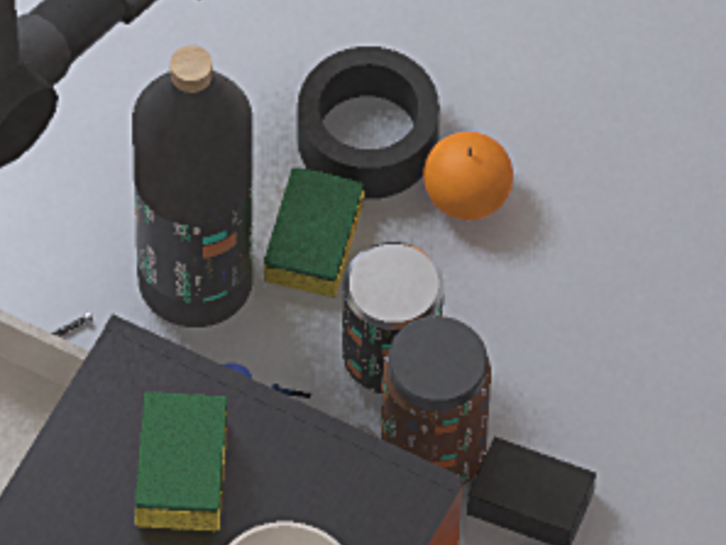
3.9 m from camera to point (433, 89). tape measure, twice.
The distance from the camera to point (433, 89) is 3.9 m.
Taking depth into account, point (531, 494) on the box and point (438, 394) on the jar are 0.11 m apart.
